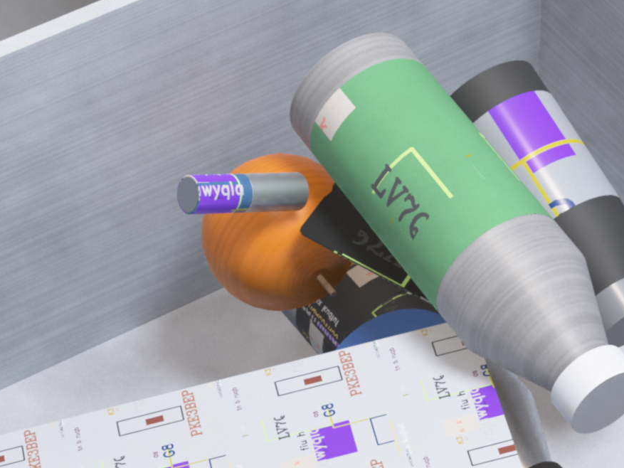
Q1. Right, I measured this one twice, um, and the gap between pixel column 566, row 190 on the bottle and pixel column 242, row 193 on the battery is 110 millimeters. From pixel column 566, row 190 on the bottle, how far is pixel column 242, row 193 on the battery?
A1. Pixel column 566, row 190 on the bottle and pixel column 242, row 193 on the battery are 110 millimeters apart.

